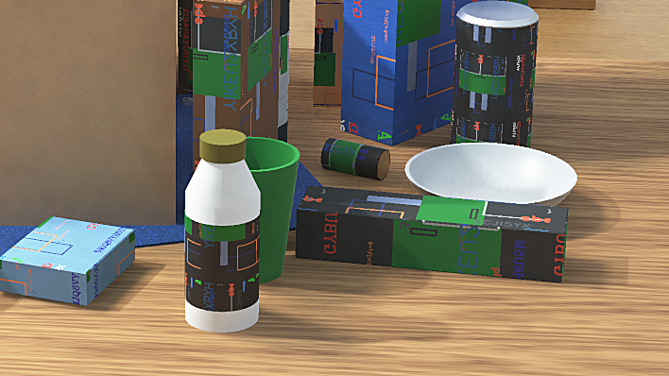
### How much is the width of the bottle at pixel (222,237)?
About 5 centimetres.

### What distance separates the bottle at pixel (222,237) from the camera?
About 124 centimetres.

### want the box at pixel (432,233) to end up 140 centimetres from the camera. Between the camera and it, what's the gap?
About 135 centimetres.

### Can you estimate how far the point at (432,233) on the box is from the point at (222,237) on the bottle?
About 18 centimetres.

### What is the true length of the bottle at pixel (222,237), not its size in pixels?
About 13 centimetres.

